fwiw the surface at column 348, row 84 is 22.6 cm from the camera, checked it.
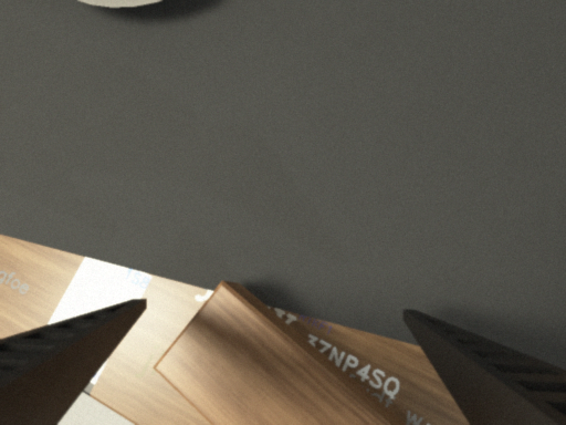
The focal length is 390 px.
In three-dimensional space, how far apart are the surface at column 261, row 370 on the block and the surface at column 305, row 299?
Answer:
Straight line: 5 cm.
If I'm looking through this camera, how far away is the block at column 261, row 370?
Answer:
16.4 cm.
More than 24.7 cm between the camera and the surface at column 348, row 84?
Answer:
No.
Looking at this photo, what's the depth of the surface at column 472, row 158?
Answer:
That's 20.9 cm.
